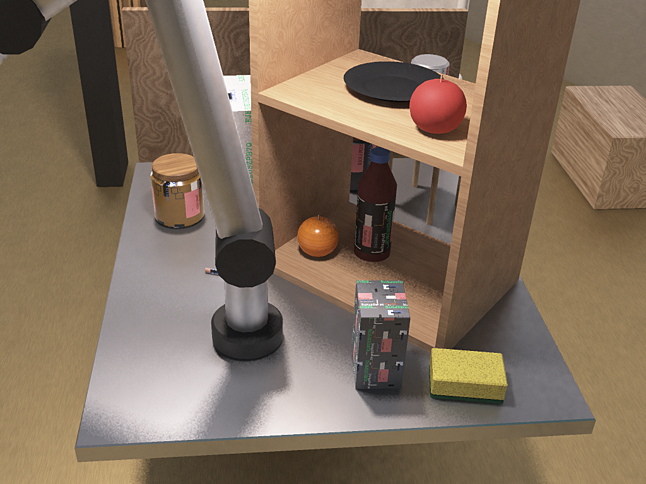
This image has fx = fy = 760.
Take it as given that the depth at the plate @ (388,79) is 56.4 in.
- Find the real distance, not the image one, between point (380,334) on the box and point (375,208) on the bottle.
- 13.9 in
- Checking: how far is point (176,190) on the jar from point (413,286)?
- 21.4 in
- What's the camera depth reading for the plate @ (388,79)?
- 56.4 in
